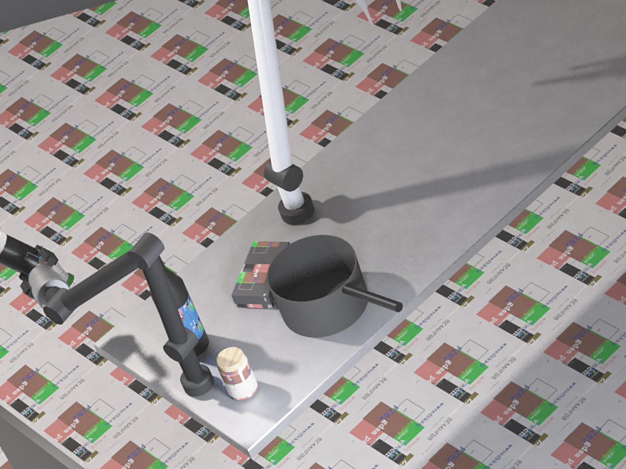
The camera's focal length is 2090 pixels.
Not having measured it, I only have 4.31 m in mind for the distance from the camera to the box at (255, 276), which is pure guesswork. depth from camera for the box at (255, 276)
4.62 m
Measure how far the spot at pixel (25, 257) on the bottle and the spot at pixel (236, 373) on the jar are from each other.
0.54 m
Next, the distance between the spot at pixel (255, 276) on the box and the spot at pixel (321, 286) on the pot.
0.15 m
